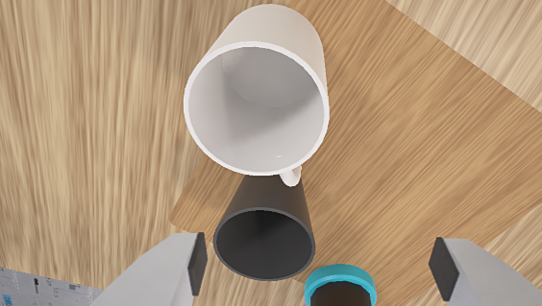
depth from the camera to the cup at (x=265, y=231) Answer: I'd say 379 mm.
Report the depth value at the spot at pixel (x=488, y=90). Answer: I'd estimate 324 mm.
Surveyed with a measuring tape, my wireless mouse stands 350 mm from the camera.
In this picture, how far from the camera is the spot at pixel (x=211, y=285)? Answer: 490 mm.
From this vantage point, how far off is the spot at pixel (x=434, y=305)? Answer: I'd say 475 mm.
